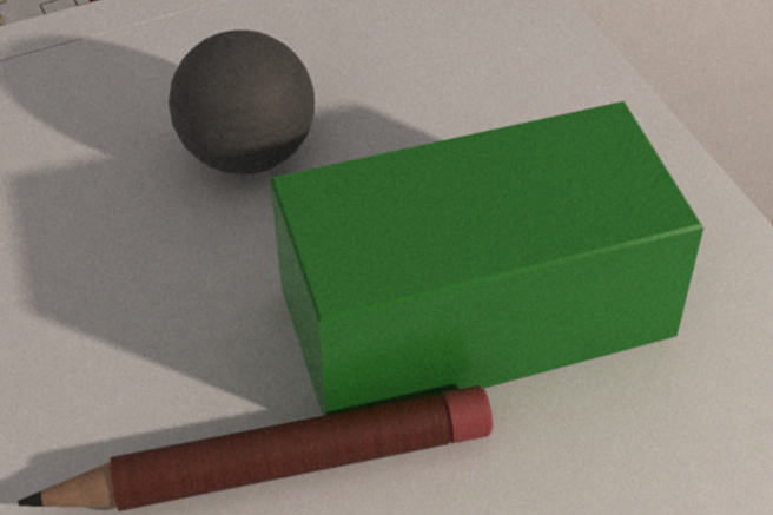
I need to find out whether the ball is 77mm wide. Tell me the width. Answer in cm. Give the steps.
Distance ≈ 35.4 cm
Edge pixels: (169, 101), (314, 101)
Size in pixels = 314 - 169 = 145 px
Focal length ≈ 1310 px
Actual size = distance * size in pixels / focal length = 35.4 * 145 / 1310 = 3.9 cm
